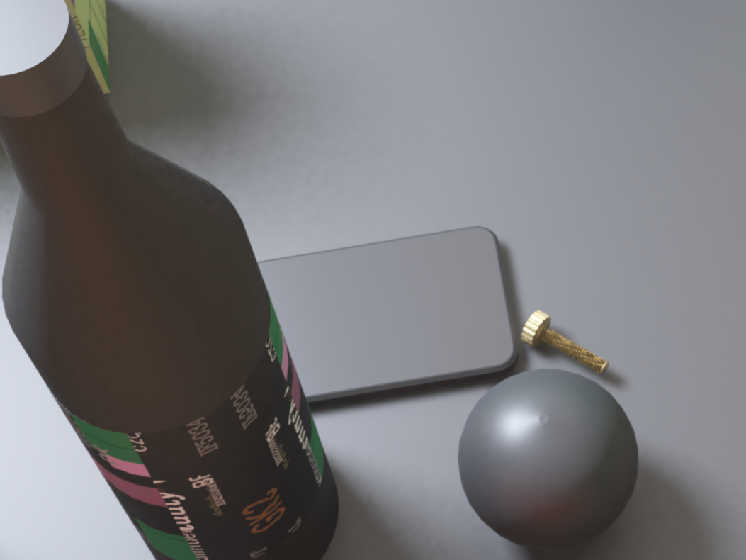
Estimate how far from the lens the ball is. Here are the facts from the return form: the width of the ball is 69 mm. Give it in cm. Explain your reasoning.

Actual size ≈ 6.9 cm, as given
Opposite edges: (484, 395), (612, 523)
Size in pixels = √((612 − 484)² + (523 − 395)²) = 181 px
Focal length ≈ 1740 px
Depth = focal length × actual size / size in pixels = 1740 × 6.9 / 181 = 66.3 cm
